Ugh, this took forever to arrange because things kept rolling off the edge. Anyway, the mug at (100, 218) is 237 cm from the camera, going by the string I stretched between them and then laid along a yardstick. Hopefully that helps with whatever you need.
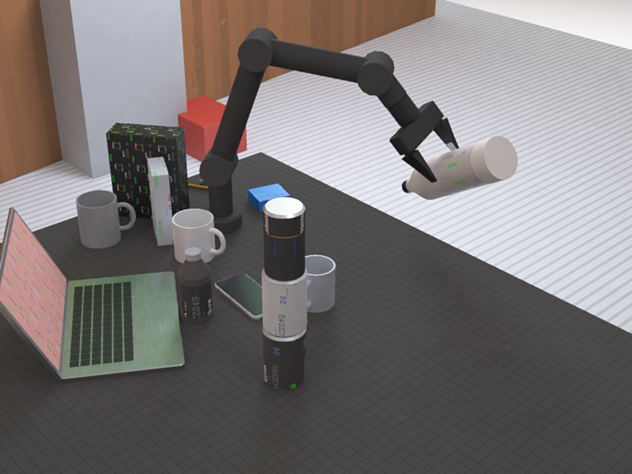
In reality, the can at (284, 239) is 8 cm wide.
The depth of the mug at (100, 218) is 237 cm.
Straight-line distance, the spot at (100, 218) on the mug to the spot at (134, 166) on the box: 20 cm.
